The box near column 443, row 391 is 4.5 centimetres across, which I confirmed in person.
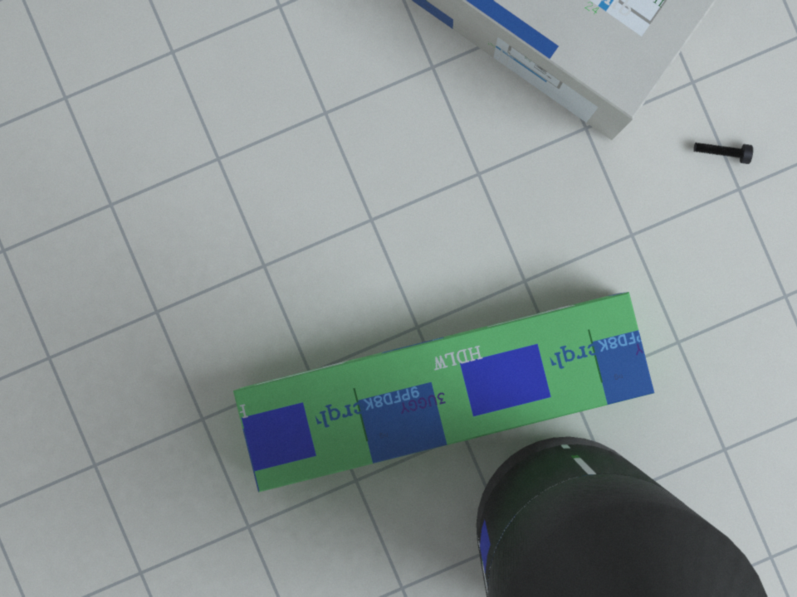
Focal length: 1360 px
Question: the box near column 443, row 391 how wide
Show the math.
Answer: Actual size ≈ 4.5 cm (from the question)
No estimate is needed, so the answer is 4.5 cm.
